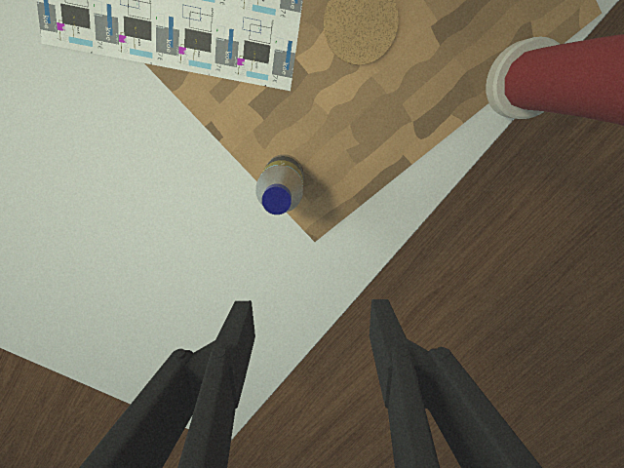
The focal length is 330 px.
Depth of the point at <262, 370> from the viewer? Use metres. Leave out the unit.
0.592

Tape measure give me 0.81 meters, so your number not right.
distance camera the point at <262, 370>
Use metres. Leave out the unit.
0.81

